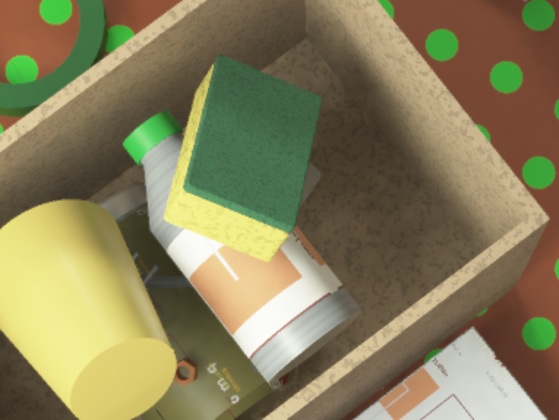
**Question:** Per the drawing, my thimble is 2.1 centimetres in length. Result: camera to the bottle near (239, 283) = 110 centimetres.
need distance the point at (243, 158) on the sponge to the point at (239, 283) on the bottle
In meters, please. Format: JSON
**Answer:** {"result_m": 0.06}

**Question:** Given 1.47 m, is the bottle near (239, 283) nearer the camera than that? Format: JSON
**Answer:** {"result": true}

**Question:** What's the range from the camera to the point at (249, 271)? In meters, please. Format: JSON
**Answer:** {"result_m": 1.1}

